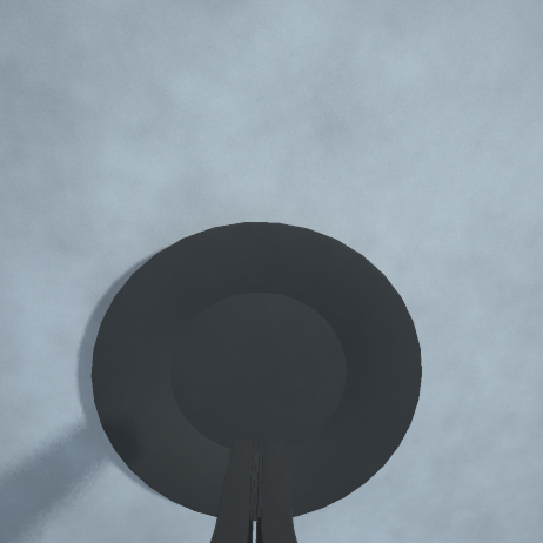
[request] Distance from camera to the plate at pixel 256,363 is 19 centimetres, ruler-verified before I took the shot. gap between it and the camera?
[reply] 19 centimetres
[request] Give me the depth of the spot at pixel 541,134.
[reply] 17.6 centimetres
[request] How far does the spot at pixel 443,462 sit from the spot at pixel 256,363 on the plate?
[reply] 12.9 centimetres
